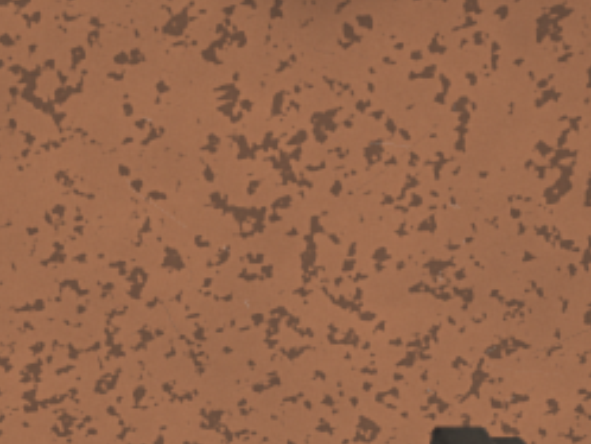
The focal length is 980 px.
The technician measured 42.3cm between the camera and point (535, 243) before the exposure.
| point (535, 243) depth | 42.3cm |
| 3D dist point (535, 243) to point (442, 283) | 4.2cm |
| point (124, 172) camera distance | 39.9cm |
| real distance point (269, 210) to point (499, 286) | 10.4cm |
